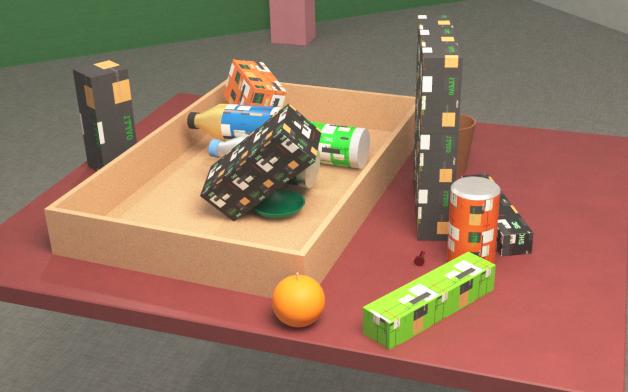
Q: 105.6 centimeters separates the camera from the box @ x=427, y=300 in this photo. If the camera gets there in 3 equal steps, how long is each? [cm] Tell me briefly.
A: That comes to 35.2 centimeters.
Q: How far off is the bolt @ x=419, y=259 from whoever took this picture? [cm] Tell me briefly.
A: The depth of the bolt @ x=419, y=259 is 119.7 centimeters.
